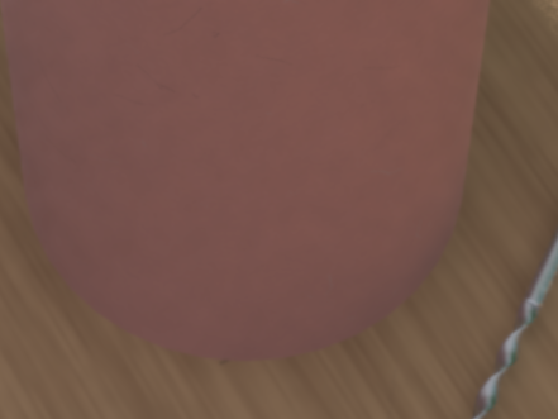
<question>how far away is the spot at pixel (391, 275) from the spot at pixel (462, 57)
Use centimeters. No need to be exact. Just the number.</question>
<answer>4</answer>
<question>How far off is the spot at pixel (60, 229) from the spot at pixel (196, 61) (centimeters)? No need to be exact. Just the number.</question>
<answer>7</answer>
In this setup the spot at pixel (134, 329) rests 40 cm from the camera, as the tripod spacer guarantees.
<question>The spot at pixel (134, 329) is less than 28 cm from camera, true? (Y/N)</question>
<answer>N.</answer>
